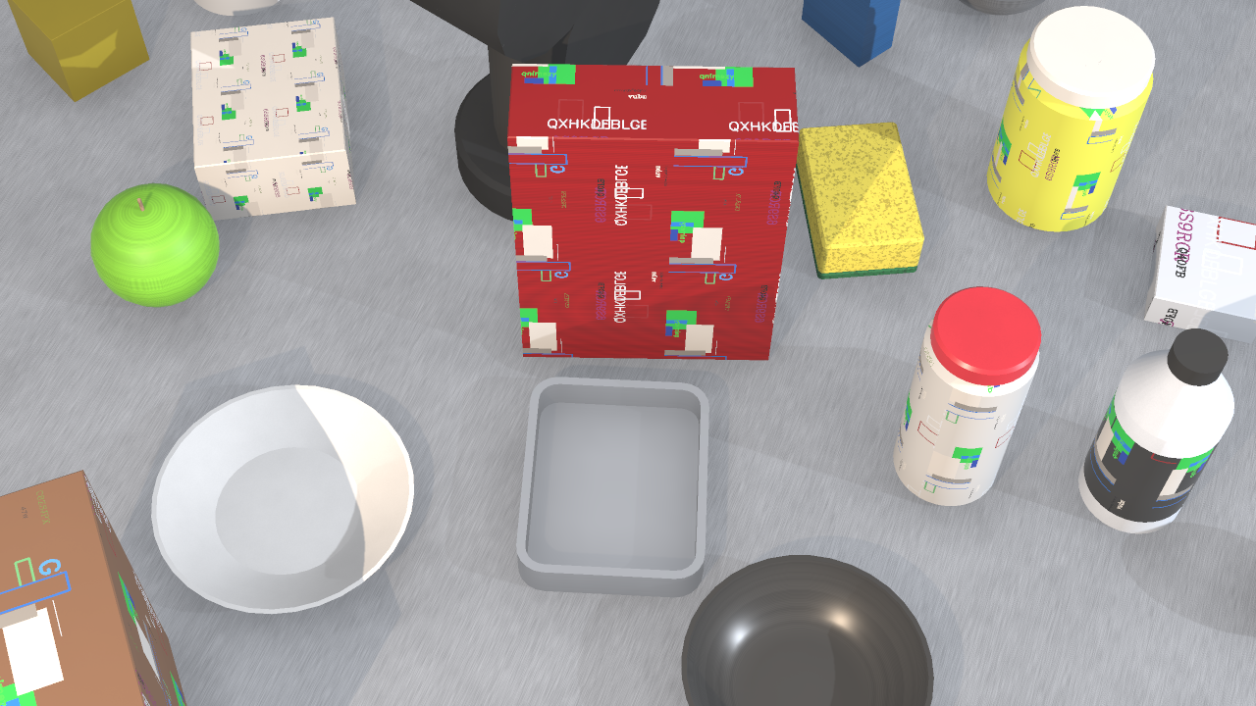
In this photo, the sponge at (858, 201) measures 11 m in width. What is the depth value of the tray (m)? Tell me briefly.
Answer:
Maybe 1.08 m.
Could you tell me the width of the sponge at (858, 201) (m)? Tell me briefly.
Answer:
It looks closer to 0.073 m, so I'd double-check that 11 m.
